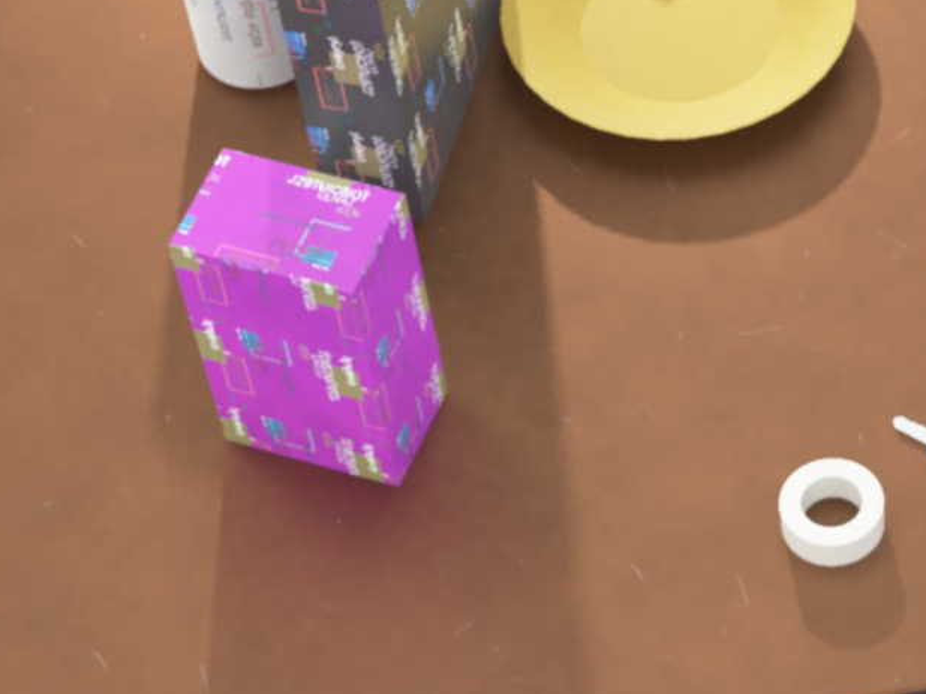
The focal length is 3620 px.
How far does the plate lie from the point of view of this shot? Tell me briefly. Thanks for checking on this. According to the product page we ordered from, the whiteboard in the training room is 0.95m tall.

The scene depth at the plate is 2.07m.

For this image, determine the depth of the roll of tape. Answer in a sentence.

The range from the camera to the roll of tape is 1.83m.

